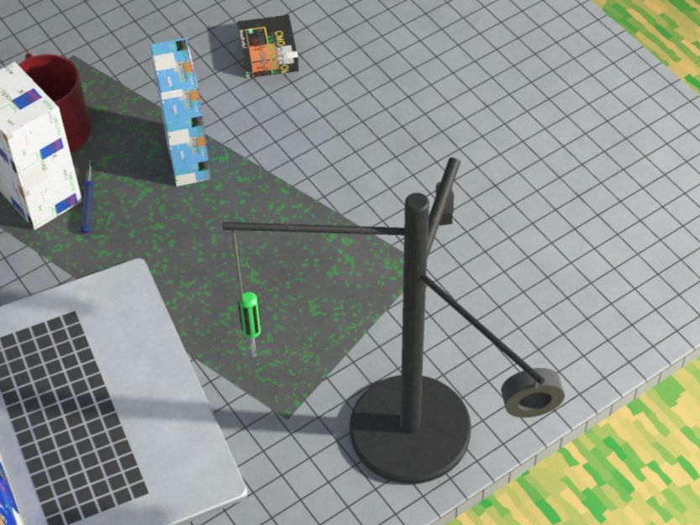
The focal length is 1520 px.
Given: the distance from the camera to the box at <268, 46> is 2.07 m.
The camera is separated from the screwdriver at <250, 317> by 1.5 m.
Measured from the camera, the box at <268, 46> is 2.07 m away.
